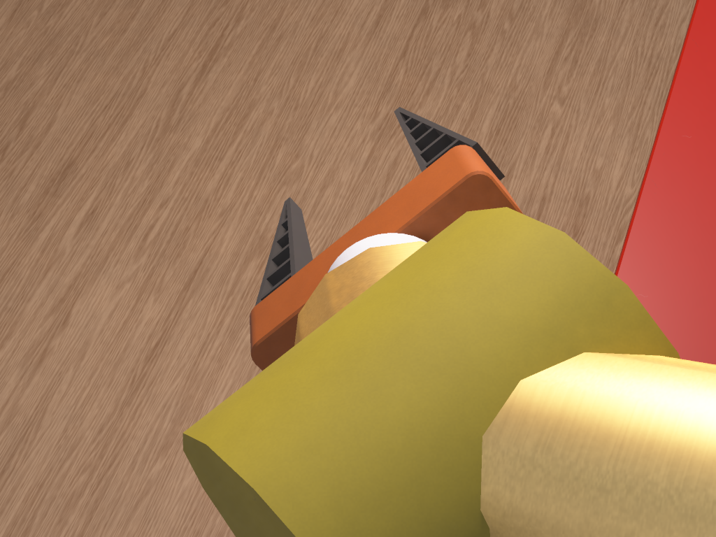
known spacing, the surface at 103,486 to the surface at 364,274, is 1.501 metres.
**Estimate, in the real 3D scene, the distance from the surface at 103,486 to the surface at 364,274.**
1.501 metres

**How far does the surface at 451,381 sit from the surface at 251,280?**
1.692 metres

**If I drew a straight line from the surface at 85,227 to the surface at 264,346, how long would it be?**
1.665 metres

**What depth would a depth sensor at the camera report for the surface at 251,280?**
1.955 metres

